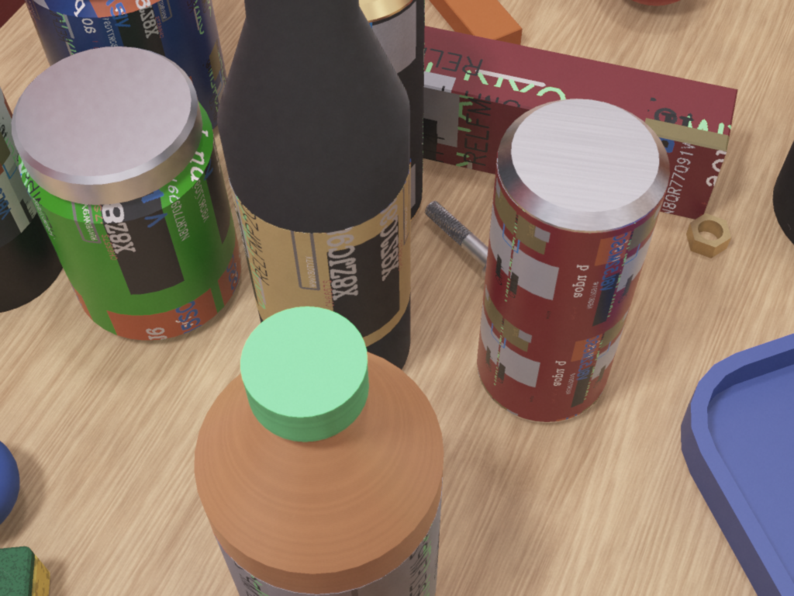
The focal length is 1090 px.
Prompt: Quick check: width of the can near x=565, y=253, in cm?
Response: The can near x=565, y=253: about 5.1cm.

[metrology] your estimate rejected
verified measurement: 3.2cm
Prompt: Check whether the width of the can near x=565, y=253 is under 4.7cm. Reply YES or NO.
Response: YES

